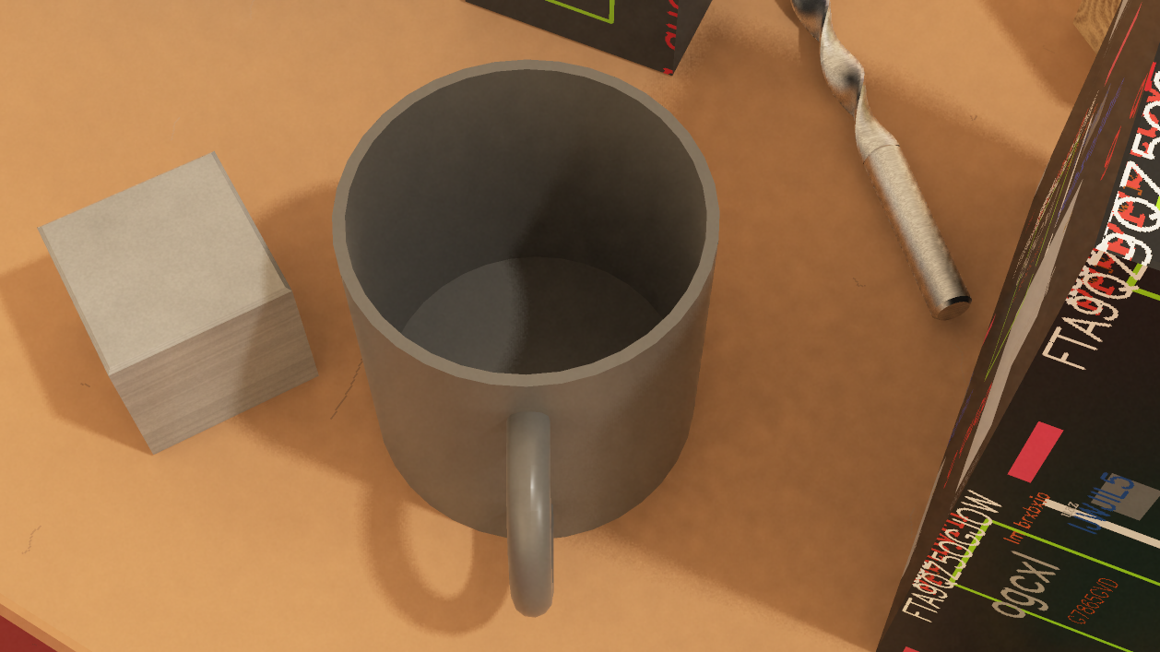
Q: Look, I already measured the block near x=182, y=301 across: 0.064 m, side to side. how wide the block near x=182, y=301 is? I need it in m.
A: 0.064 m wide.
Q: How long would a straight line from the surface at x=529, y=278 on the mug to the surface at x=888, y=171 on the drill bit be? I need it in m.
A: I get 0.143 m.
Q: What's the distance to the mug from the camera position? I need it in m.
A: That's 0.598 m.
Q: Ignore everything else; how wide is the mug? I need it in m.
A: 0.113 m wide.
